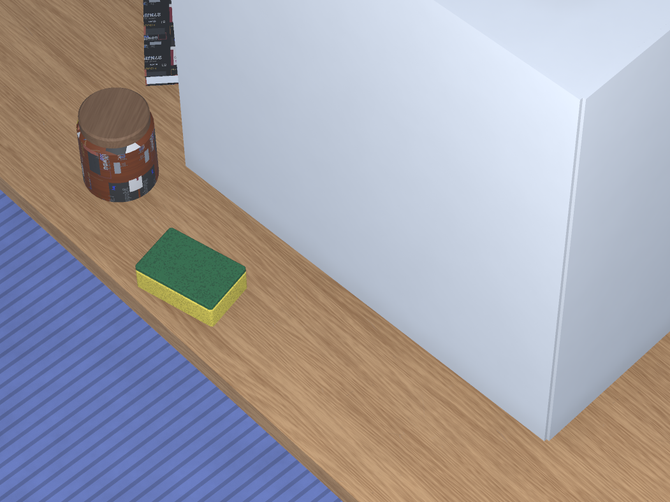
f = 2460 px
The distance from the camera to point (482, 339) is 239 cm.
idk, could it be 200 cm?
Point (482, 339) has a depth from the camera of 239 cm.
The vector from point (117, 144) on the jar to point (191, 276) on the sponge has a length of 16 cm.
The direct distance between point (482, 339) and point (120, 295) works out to 41 cm.
